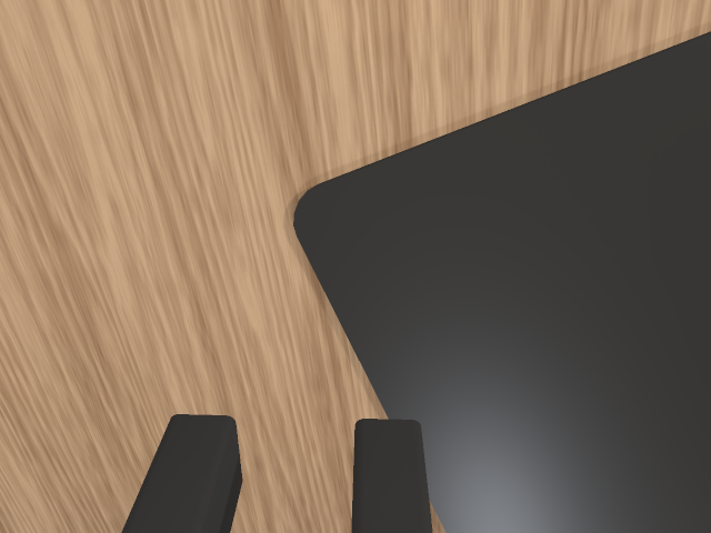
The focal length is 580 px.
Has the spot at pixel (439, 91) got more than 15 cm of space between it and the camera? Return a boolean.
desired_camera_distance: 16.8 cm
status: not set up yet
false
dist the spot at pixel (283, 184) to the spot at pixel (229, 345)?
5.1 cm
